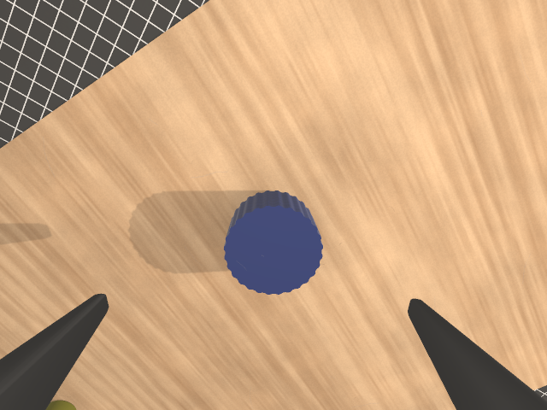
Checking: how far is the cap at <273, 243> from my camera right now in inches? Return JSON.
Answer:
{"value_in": 5.8}
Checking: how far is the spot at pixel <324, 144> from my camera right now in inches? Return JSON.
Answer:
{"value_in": 6.3}
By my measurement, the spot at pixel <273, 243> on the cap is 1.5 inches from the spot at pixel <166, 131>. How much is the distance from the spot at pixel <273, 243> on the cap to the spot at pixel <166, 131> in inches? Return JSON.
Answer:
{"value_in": 1.5}
